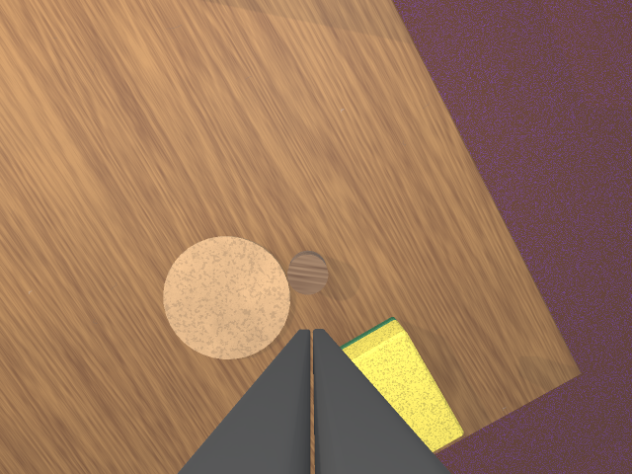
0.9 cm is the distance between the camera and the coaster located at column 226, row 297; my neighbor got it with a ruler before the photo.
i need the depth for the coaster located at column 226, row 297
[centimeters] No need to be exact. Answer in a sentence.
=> 0.9 cm can't be right. It looks like about 25 cm.
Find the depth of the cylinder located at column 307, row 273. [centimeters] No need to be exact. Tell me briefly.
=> About 23 cm.
